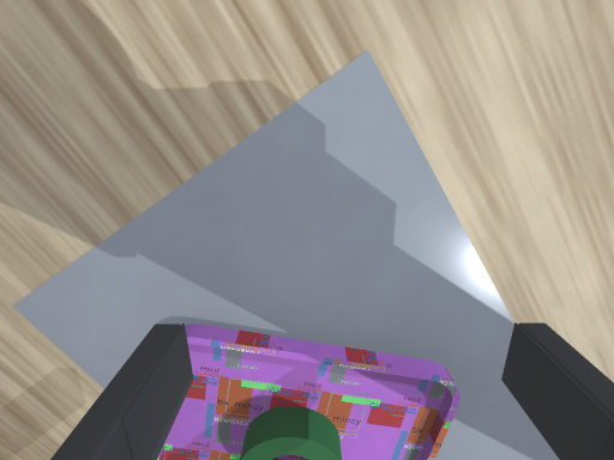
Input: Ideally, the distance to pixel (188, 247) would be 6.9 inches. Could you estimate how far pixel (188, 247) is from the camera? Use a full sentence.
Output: The range from the camera to pixel (188, 247) is 6 inches.
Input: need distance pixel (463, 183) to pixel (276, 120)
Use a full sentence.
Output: The distance from pixel (463, 183) to pixel (276, 120) is 3.5 inches.
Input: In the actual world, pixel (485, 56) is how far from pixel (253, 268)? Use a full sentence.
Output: From pixel (485, 56) to pixel (253, 268) it is 5.3 inches.
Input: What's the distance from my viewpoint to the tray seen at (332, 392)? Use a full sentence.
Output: The distance from the camera to the tray seen at (332, 392) is 7 inches.
